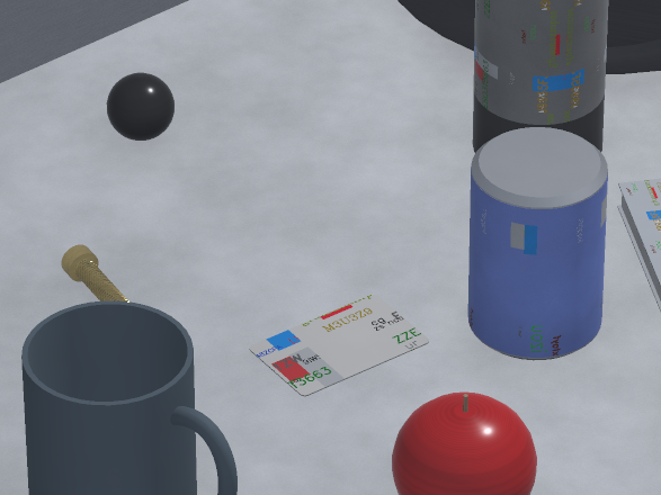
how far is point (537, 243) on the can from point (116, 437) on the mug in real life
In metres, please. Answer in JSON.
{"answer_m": 0.28}
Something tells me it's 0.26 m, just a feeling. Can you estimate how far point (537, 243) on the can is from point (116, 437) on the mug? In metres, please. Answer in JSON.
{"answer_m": 0.28}
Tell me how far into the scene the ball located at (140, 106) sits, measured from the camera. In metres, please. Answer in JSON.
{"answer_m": 2.67}
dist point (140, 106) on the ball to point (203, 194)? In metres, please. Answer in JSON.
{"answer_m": 0.07}
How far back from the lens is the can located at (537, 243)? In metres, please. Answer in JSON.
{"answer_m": 2.48}
